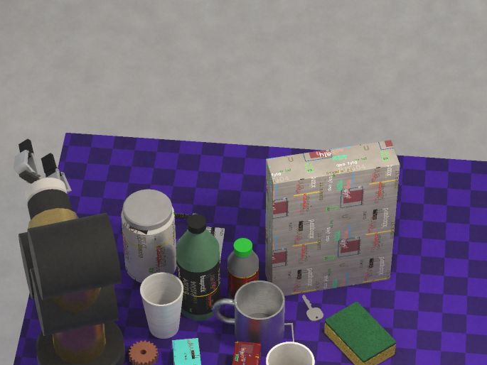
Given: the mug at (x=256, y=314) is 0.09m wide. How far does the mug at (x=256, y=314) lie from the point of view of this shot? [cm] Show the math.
True size = 9.0 cm (from the question)
Edge pixels: (234, 330), (285, 300)
Size in pixels = sqrt((285 - 234)**2 + (330 - 300)**2) = 59 px
Focal length ~ 1870 px
Distance = focal length * true size / size in pixels = 1870 * 9.0 / 59 = 285.3 cm
